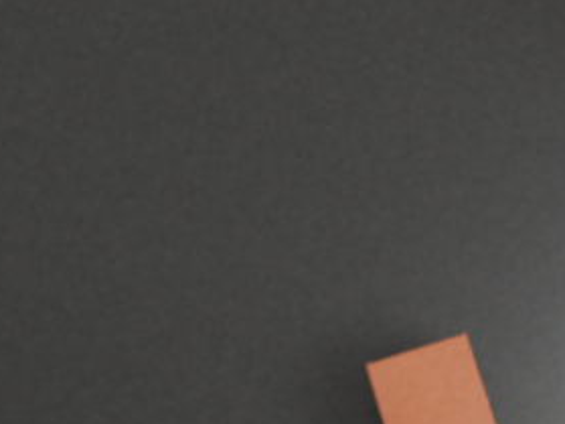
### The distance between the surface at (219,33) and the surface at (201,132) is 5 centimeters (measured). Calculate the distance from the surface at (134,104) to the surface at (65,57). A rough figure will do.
4 centimeters

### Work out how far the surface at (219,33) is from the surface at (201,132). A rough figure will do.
5 centimeters

